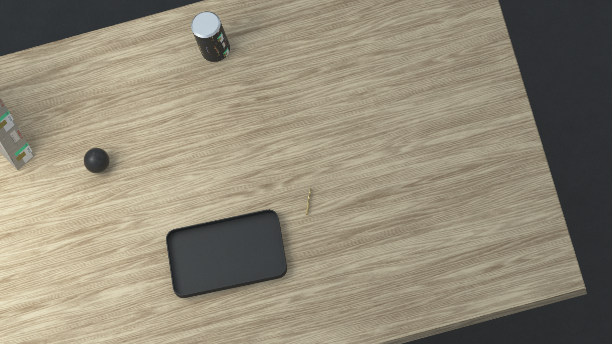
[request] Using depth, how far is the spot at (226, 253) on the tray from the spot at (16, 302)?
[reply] ~1.5 feet
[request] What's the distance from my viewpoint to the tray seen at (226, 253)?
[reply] ~16.8 feet
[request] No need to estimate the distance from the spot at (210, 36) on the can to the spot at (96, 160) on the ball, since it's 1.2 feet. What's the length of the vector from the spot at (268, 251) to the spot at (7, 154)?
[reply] ~2 feet
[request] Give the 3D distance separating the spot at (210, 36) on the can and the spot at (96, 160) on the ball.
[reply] 1.2 feet
